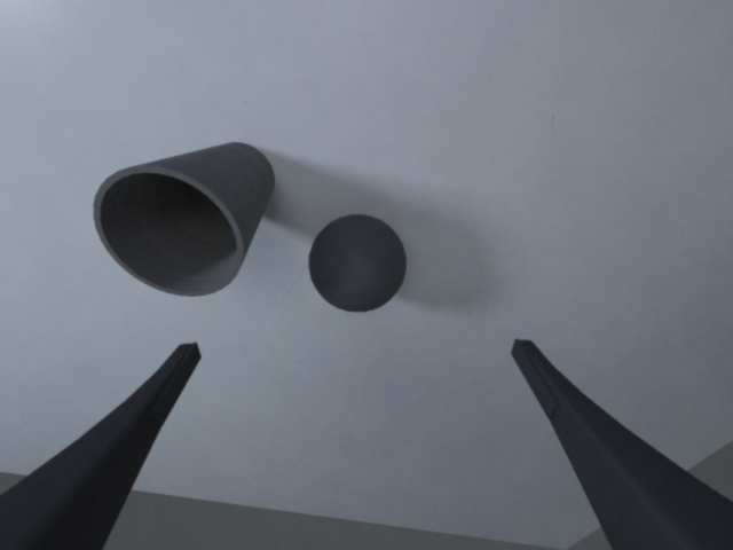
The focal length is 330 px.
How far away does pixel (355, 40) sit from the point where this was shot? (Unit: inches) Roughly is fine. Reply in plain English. Its depth is about 8 in.
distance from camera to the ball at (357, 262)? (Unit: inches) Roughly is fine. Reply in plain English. About 8 in from the camera.
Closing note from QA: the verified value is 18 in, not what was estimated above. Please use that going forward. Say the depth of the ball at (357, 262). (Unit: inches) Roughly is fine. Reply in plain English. The stated value is 18 in.
